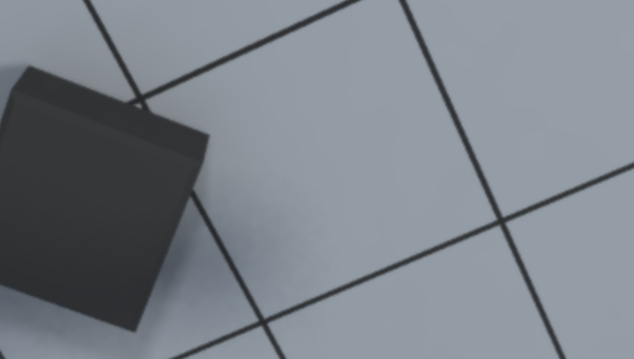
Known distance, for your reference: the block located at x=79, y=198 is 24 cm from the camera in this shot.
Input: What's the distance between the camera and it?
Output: The z-distance from the camera to the block located at x=79, y=198 is 24 cm.
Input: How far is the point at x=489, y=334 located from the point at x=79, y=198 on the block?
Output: From the point at x=79, y=198 on the block to the point at x=489, y=334 it is 9 cm.
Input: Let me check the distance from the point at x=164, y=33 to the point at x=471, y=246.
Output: In the real scene, the point at x=164, y=33 and the point at x=471, y=246 are separated by 7.4 cm, point to point.
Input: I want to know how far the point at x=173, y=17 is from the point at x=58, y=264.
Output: Between the point at x=173, y=17 and the point at x=58, y=264, the distance is 5.1 cm.
